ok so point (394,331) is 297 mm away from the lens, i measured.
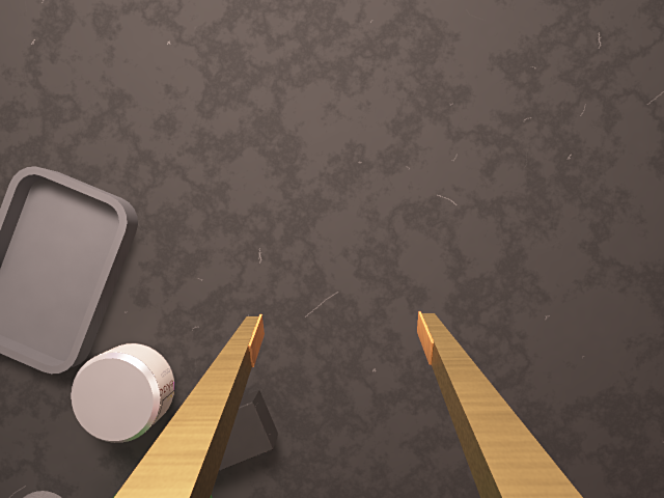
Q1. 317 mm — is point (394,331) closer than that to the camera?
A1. Yes.

